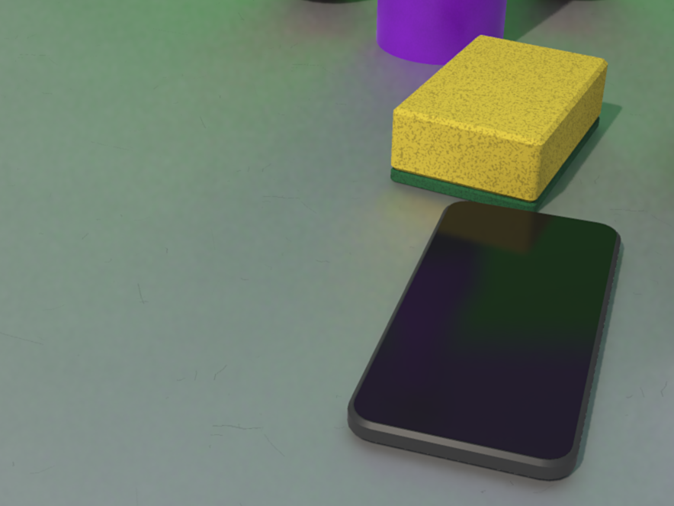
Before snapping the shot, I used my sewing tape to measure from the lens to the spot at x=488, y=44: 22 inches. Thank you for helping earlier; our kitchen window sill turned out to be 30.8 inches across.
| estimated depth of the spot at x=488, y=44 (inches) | 22 |
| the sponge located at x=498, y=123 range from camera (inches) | 18.9 |
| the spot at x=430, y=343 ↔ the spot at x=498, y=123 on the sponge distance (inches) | 5.2 |
